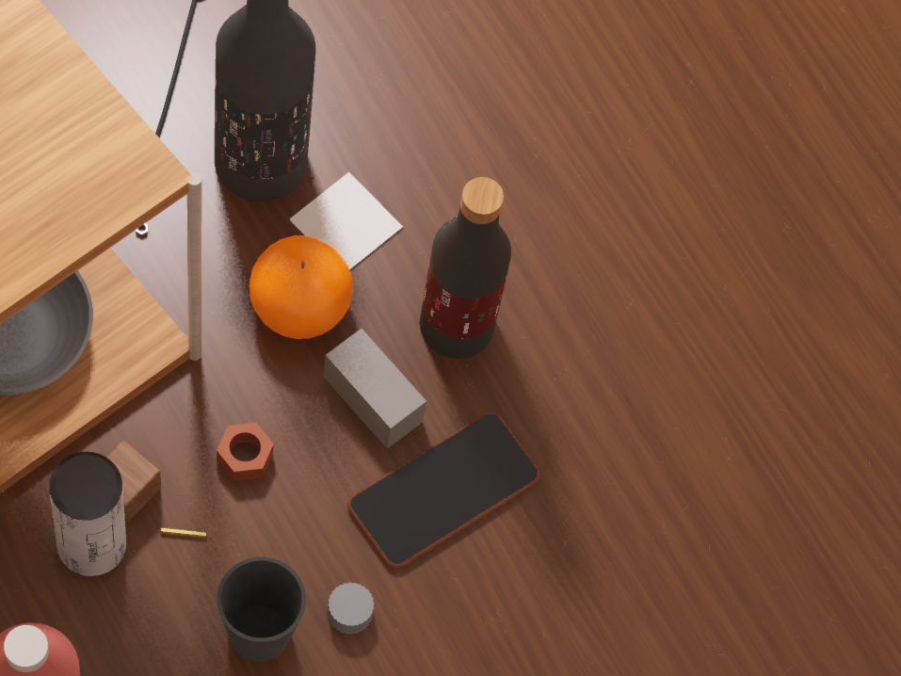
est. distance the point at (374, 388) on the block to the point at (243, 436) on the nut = 11 cm
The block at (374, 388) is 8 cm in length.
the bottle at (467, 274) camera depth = 204 cm
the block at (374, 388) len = 8 cm
